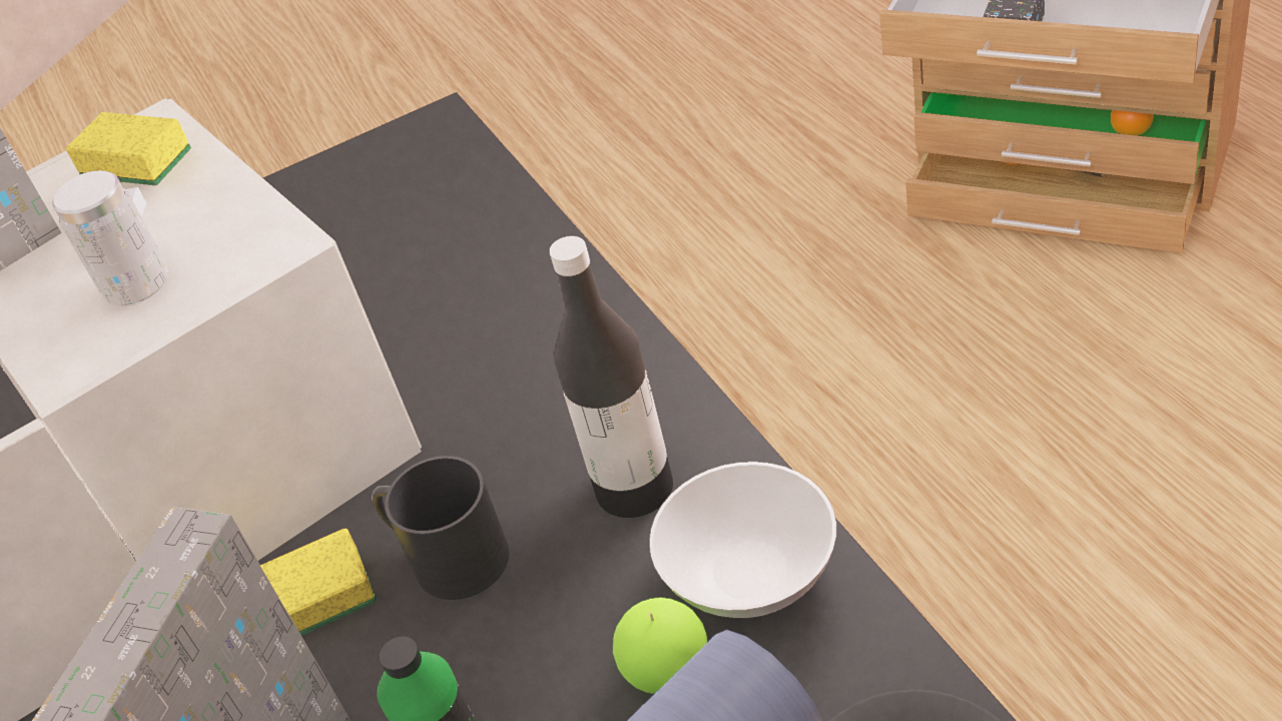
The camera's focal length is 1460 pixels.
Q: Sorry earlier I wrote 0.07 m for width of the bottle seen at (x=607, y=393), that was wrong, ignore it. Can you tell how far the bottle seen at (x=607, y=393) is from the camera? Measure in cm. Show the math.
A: Real size ≈ 7.4 cm
Edges: (561, 387), (644, 366)
Size in the image = √((644 - 561)² + (387 - 366)²) = 86 px
Depth = focal length × real size / size in the image = 1460 × 7.4 / 86 = 125.6 cm
